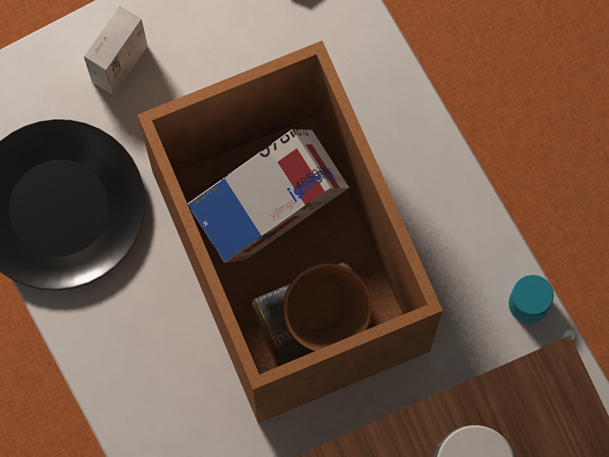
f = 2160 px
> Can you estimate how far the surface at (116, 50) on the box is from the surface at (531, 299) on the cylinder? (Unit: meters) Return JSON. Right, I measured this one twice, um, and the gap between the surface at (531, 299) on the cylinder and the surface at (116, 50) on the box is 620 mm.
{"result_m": 0.62}
